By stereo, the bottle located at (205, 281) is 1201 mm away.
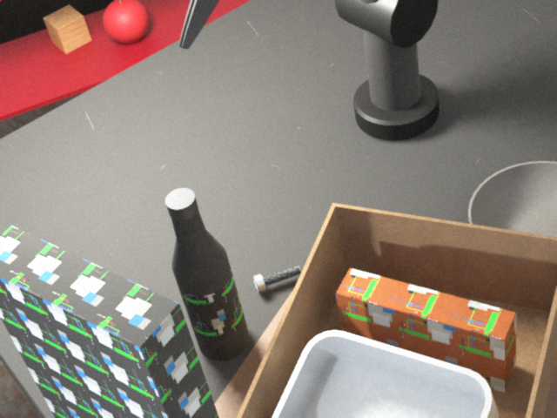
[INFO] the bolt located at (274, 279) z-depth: 1368 mm
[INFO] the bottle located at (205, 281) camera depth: 1201 mm
